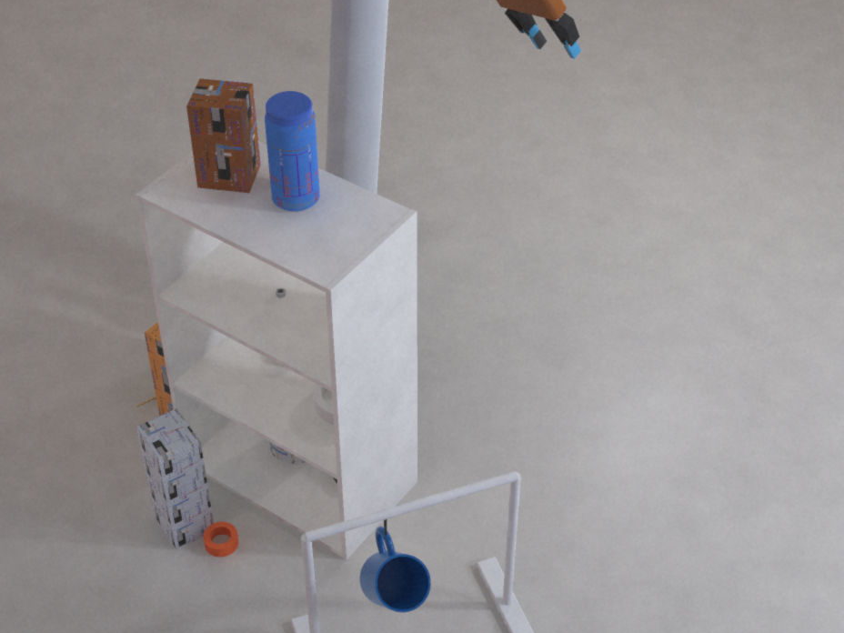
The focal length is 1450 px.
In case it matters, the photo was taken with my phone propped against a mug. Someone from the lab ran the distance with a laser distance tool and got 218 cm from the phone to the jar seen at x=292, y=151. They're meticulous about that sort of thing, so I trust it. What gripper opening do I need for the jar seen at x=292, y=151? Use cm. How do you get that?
Distance = 218.0 cm (your figure)
Endpoints: (267, 152), (316, 149)
Size in the image = √((316 - 267)² + (152 - 149)²) = 49 px
Real size = distance × size in the image / focal length = 218.0 × 49 / 1450 = 7.4 cm
